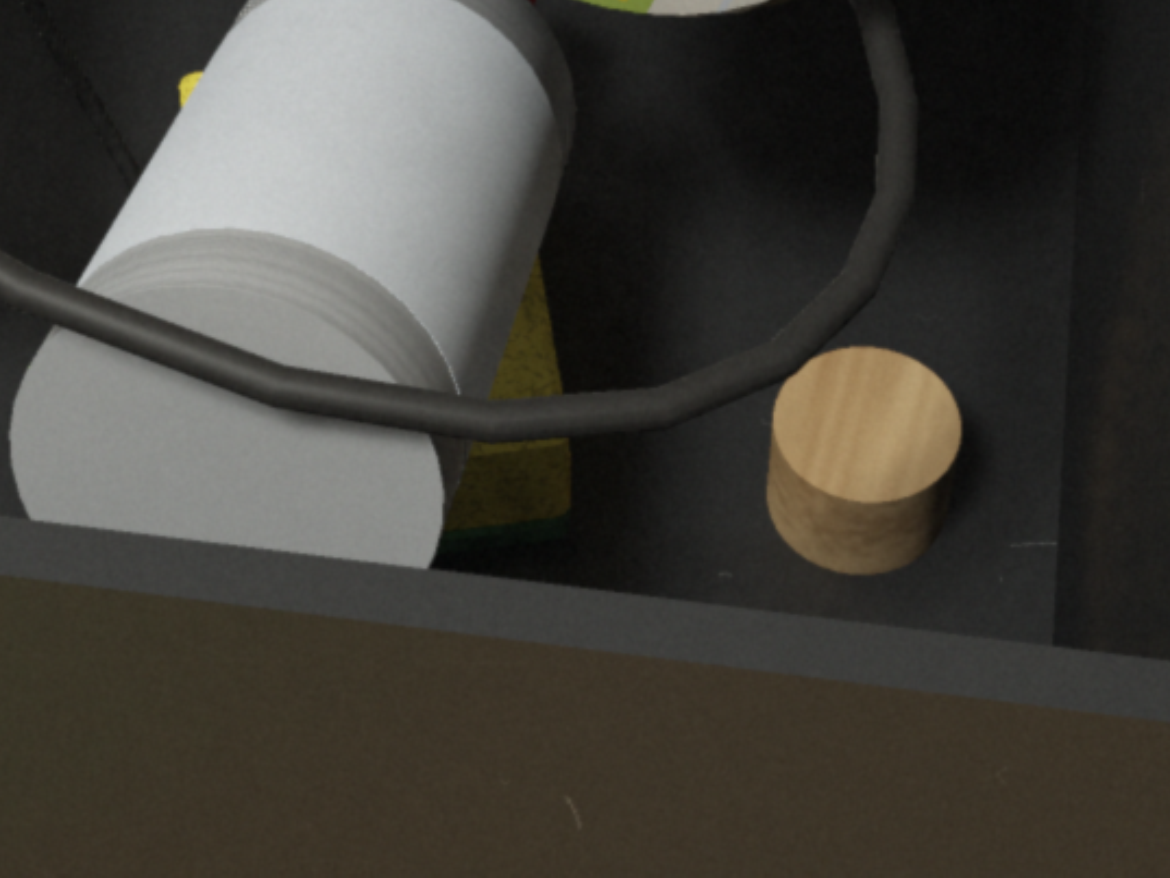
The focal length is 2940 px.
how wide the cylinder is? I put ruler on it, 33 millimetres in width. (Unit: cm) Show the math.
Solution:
Physical size ≈ 3.3 cm, as given
So the width is 3.3 cm.
